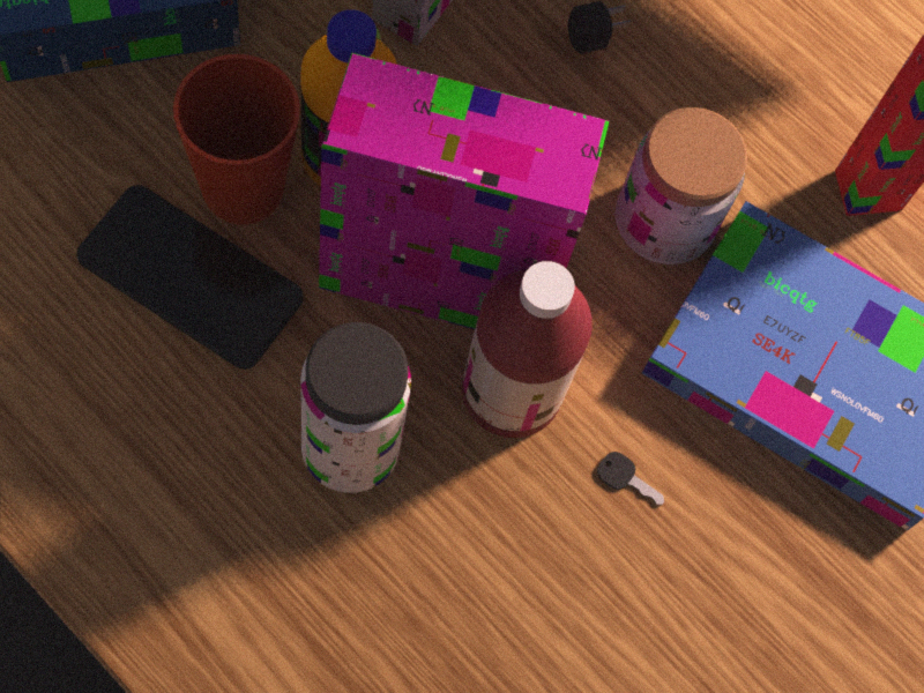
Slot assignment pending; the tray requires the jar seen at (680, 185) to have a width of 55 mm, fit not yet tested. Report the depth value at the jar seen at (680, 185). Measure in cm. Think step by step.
Physical size ≈ 7.0 cm
Edges: (633, 159), (727, 211)
Apparent size = √((727 - 633)² + (211 - 159)²) = 107 px
Focal length ≈ 1640 px
Depth = focal length · physical size / apparent size = 1640 · 7.0 / 107 = 107.3 cm
